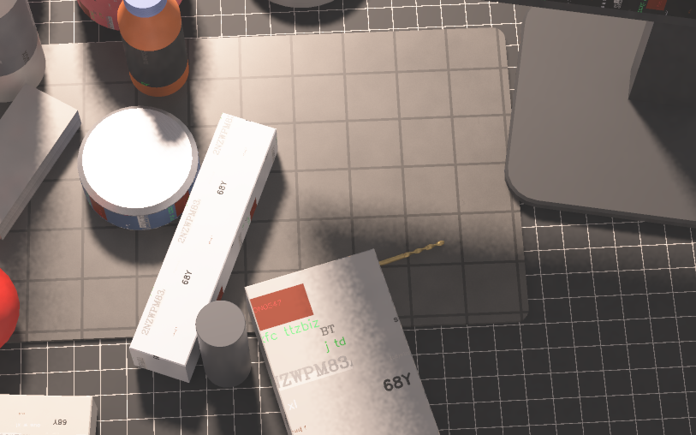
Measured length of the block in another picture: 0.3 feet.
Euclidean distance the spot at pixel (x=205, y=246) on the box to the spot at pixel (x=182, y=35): 0.5 feet.
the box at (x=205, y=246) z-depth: 4.1 feet.
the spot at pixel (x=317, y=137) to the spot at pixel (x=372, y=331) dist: 0.6 feet.
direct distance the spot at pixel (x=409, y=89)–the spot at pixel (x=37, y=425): 1.2 feet.
